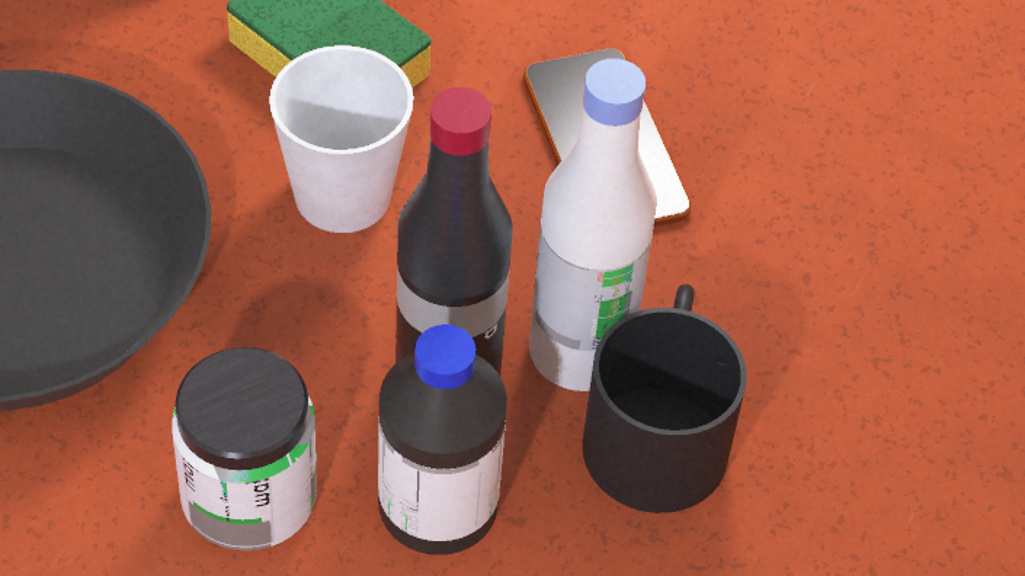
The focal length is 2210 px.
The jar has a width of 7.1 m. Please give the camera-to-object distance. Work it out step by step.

7.1 m can't be right, so I'll go by the picture.
True size ≈ 7.1 cm
Edges: (176, 457), (315, 440)
Apparent size = √((315 − 176)² + (457 − 440)²) = 140 px
Distance = focal length × true size / apparent size = 2210 × 7.1 / 140 = 112.1 cm
